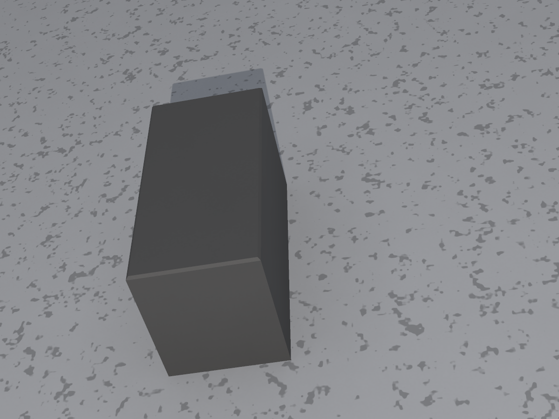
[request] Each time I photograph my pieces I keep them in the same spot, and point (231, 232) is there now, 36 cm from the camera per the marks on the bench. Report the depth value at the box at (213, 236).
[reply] 36.1 cm
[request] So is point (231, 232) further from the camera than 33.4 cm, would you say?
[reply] yes
